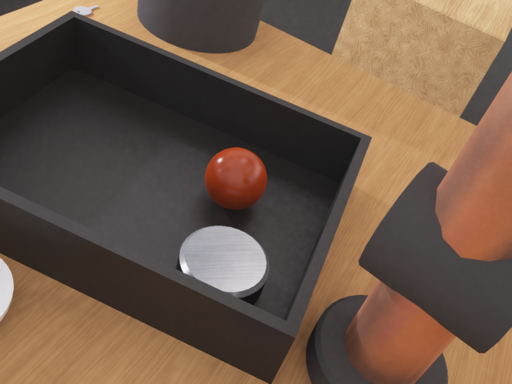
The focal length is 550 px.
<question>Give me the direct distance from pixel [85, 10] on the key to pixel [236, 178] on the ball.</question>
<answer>44.7 centimeters.</answer>
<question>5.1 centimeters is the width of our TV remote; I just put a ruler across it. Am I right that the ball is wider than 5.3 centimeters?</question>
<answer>Yes.</answer>
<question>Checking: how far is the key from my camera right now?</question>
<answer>83.6 centimeters.</answer>
